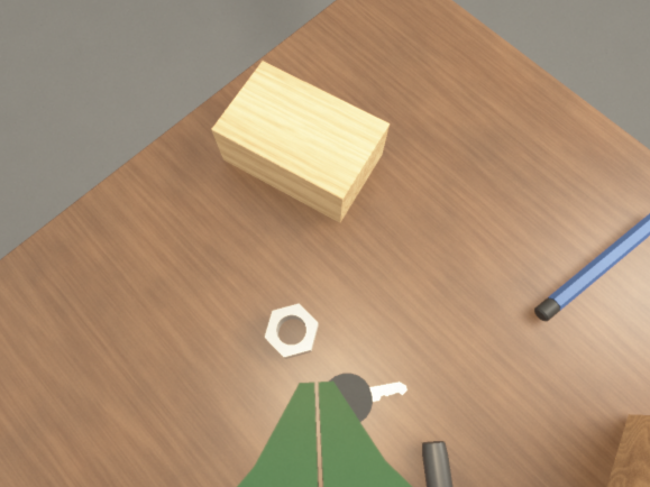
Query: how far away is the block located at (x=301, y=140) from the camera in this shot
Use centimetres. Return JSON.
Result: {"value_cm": 26.6}
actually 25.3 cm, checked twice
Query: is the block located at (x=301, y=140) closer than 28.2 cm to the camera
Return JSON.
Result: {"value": true}
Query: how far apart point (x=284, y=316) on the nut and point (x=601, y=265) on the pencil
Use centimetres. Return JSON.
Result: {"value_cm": 17.3}
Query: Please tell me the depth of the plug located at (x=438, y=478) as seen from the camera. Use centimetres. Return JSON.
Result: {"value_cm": 22.1}
